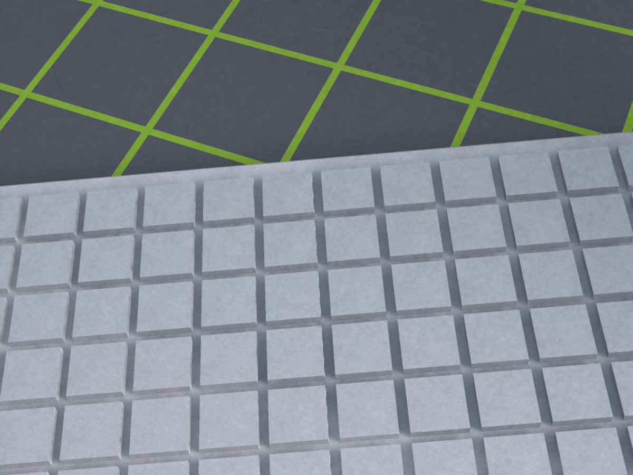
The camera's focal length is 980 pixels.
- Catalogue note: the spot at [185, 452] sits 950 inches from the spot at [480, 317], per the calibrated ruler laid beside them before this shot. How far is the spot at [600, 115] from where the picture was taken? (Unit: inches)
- 13.5 inches.
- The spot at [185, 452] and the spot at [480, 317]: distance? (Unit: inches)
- It looks closer to 3.6 inches, so I'd double-check that 950 inches.
